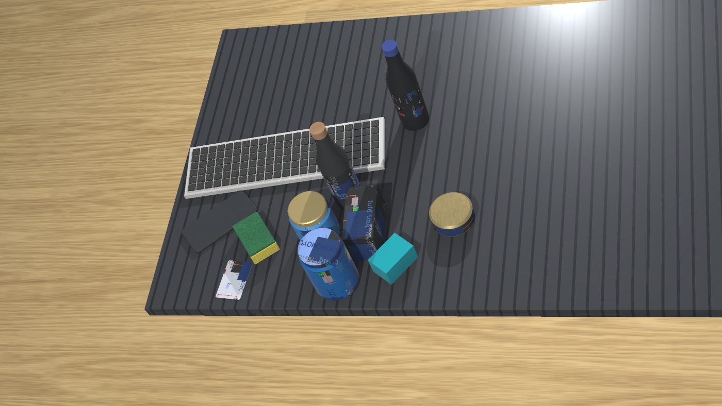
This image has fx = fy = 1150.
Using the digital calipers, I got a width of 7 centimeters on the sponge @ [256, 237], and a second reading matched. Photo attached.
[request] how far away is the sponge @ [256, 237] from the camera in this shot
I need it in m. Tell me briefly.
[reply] 2.79 meters.
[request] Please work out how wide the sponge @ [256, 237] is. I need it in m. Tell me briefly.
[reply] From what you told me, 0.07 meters.
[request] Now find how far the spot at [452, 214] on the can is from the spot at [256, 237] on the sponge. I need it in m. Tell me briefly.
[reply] It comes to 0.48 meters.
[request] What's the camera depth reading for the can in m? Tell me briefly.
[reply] 2.68 meters.
